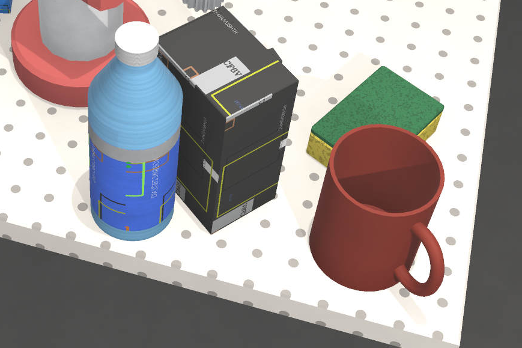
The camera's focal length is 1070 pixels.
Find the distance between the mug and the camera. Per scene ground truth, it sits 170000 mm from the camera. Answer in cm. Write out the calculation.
170000 mm can't be right, so I'll go by the picture.
Actual span ≈ 8.5 cm
Edges: (318, 202), (432, 213)
Span in the image = √((432 - 318)² + (213 - 202)²) = 115 px
Distance = focal length · actual span / span in the image = 1070 · 8.5 / 115 = 79.1 cm
